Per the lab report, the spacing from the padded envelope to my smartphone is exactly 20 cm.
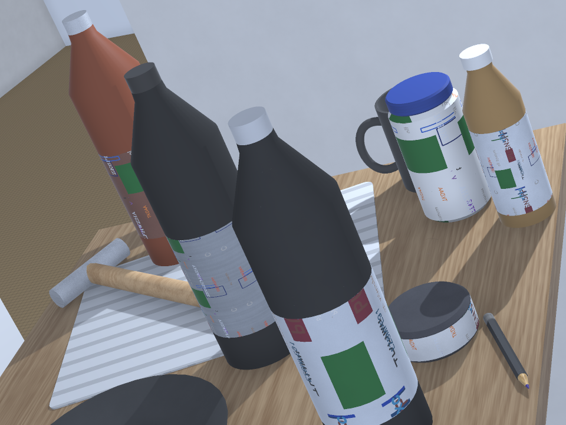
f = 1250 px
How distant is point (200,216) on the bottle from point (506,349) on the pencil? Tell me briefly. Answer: 29.9 cm
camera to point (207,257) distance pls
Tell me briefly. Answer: 116.4 cm from the camera.
